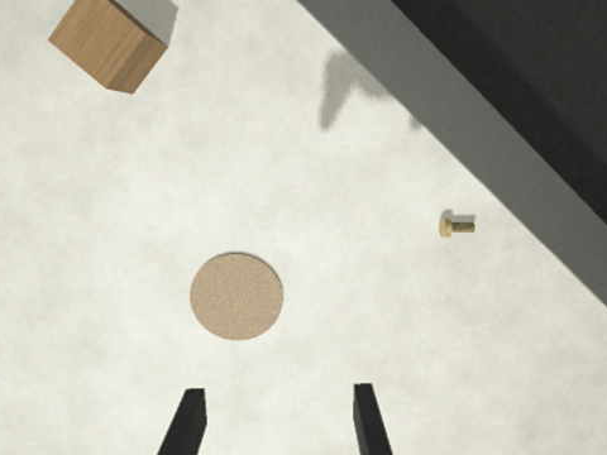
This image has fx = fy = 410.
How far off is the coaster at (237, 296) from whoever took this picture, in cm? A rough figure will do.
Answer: 40
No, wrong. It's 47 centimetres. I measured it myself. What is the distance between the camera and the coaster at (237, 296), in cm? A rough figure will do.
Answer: 47
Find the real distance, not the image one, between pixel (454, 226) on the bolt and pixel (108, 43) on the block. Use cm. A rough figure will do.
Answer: 38
